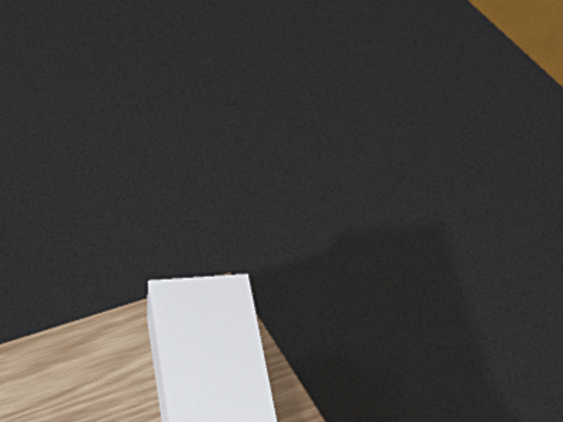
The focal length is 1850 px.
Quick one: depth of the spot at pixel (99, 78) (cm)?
104.1
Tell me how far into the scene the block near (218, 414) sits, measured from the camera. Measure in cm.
71
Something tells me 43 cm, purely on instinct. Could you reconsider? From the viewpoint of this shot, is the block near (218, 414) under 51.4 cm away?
no
